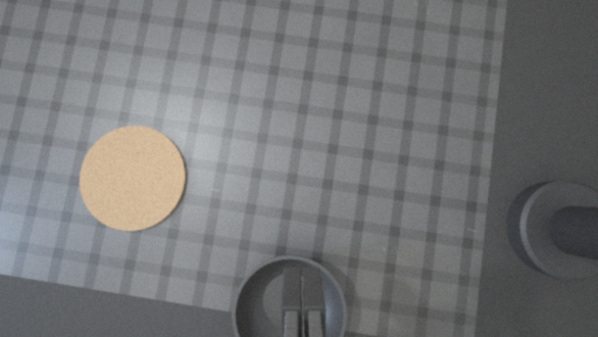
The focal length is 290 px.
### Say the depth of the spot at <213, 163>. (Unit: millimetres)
284

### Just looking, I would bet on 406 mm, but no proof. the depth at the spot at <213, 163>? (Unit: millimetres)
284

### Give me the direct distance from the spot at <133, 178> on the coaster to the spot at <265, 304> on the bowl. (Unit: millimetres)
176

